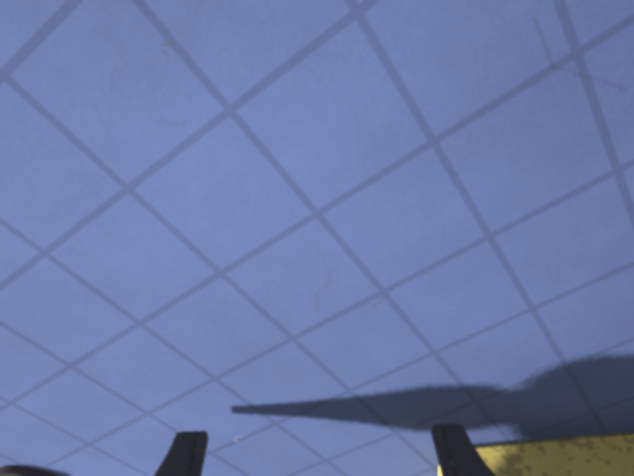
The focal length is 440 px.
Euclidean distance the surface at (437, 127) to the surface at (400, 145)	0.3 inches.
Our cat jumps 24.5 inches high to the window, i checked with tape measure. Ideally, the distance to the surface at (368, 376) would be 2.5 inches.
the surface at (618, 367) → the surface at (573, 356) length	0.6 inches.
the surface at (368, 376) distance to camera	5.1 inches.
